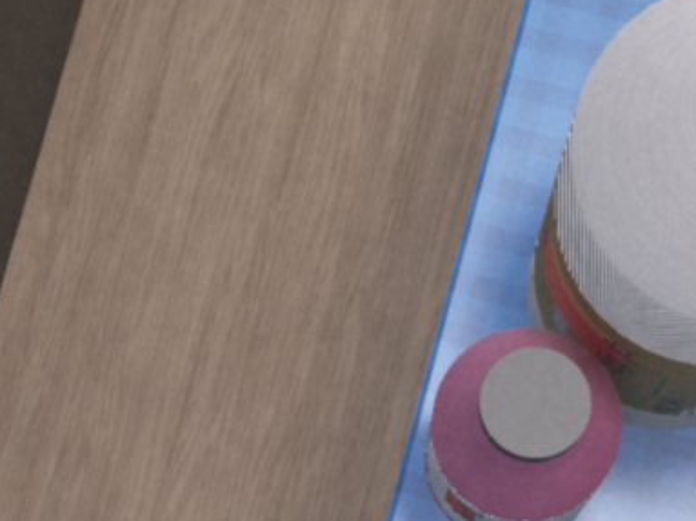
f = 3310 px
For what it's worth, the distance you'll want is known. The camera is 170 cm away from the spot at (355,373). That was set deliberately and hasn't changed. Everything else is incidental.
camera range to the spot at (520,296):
93.3 cm
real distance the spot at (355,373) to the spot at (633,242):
98.6 cm
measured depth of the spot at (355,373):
170 cm
